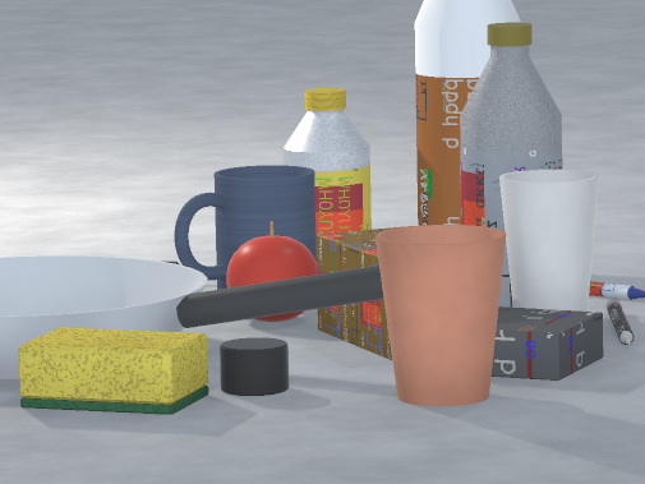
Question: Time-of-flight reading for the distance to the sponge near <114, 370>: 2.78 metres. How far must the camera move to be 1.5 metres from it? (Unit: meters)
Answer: That comes to 1.28 metres.

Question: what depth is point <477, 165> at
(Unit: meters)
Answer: 3.07 metres from the camera.

